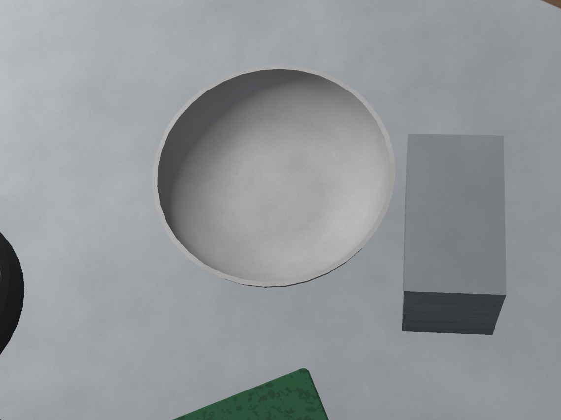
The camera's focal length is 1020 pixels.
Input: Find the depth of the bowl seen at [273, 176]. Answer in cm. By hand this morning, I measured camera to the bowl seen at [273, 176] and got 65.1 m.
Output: 65.1 m can't be right. It looks like about 65.1 centimetres.
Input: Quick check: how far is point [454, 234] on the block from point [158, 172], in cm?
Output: roughly 18.8 centimetres
